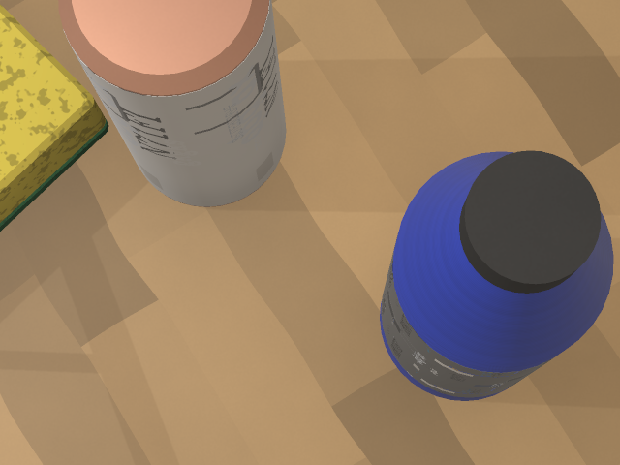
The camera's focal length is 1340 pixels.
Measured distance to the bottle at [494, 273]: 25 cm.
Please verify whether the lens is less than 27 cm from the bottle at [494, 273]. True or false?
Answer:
True.
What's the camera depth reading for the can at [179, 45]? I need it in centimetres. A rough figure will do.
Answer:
The camera is 28 cm from the can at [179, 45].
